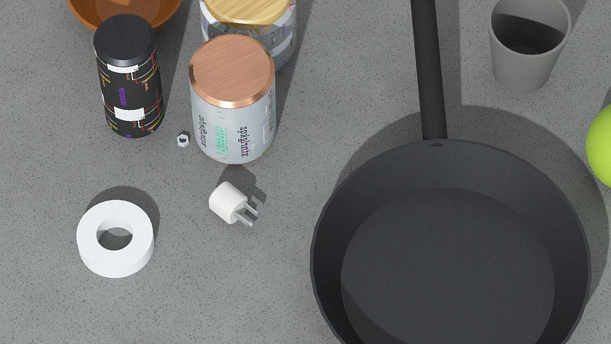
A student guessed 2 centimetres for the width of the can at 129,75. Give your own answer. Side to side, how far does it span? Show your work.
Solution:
Distance from the camera ≈ 183.5 cm
Endpoints: (100, 80), (159, 70)
Apparent size = √((159 - 100)² + (80 - 70)²) = 60 px
Focal length ≈ 2120 px
Real size = distance from the camera × apparent size / focal length = 183.5 × 60 / 2120 = 5.2 cm
